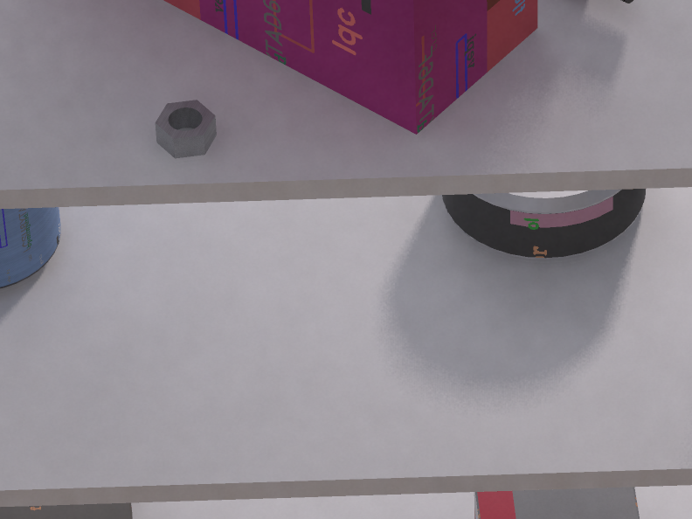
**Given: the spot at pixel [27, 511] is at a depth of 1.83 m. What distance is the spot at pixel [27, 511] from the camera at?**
It's 1.83 m.

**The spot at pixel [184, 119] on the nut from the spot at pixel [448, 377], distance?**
0.19 m

